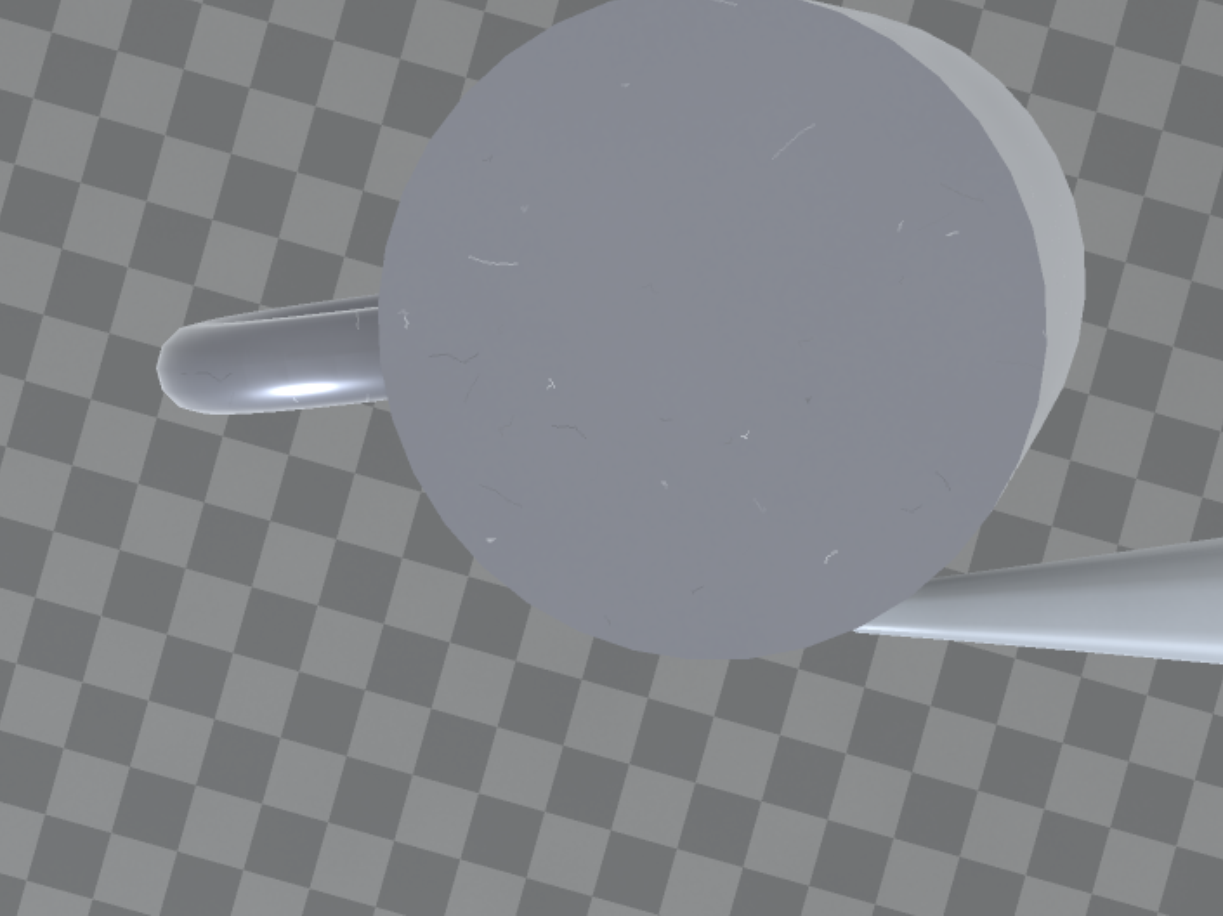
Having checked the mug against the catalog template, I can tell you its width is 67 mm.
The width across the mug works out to 67 mm.
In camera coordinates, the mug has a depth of 388 mm.
